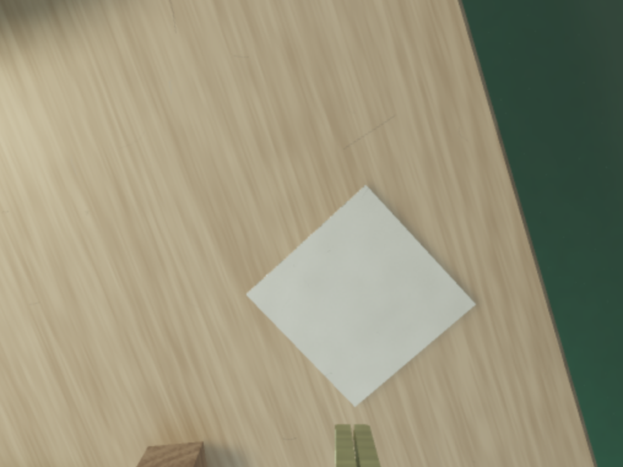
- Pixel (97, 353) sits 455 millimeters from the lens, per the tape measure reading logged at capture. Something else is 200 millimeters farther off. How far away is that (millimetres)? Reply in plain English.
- Going by the figure you gave, it's 655 millimeters.
